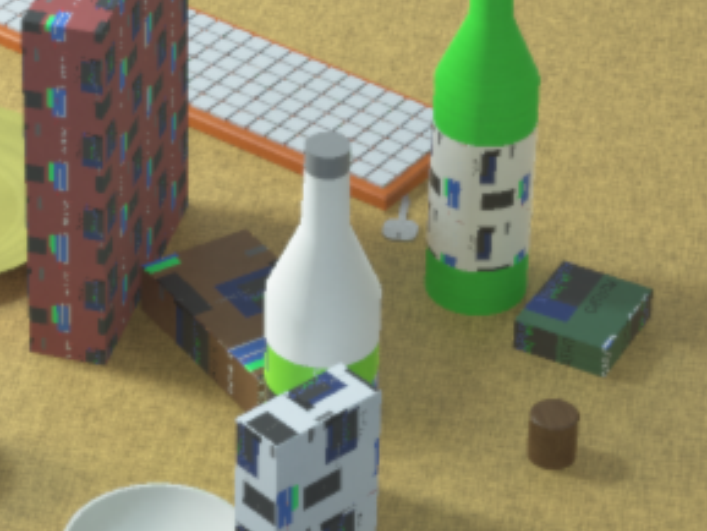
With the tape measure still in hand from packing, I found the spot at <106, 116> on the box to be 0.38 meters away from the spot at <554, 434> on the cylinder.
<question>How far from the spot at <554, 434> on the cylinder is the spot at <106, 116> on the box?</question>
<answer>It's 0.38 meters, as stated.</answer>
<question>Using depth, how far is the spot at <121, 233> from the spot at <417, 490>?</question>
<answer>0.29 meters</answer>
